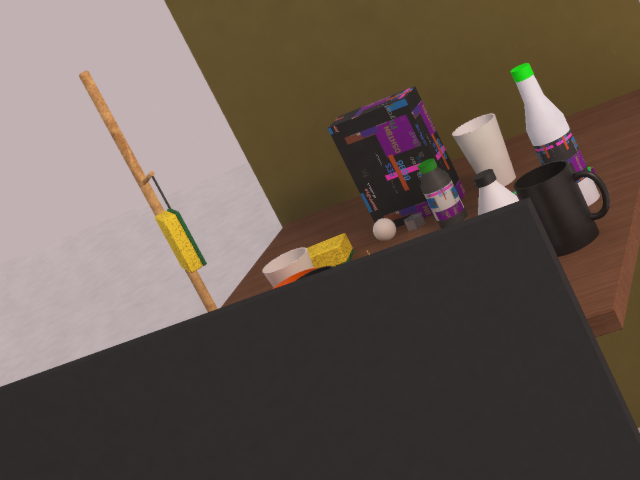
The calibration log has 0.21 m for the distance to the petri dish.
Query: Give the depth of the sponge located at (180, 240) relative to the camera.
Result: roughly 1.91 m
